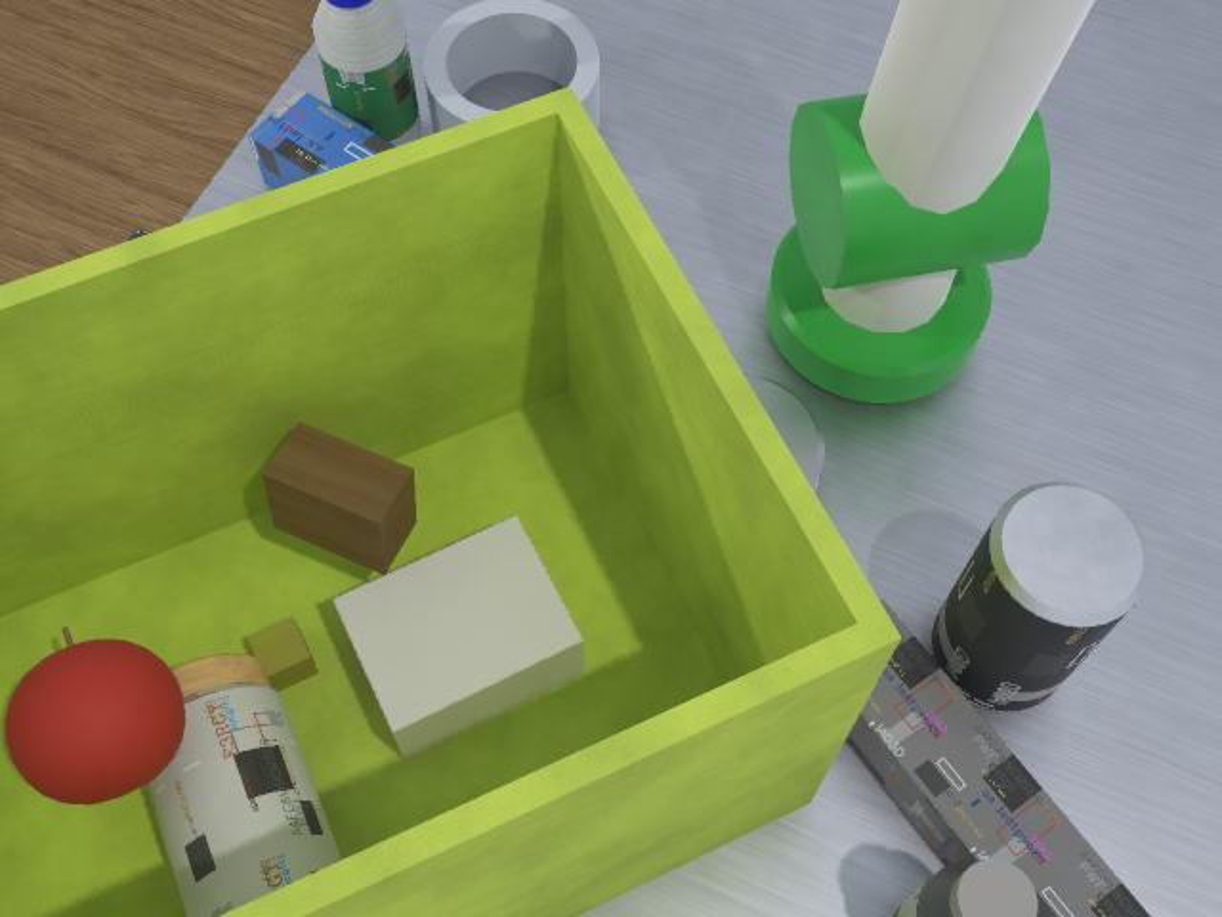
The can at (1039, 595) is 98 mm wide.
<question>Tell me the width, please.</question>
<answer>98 mm</answer>
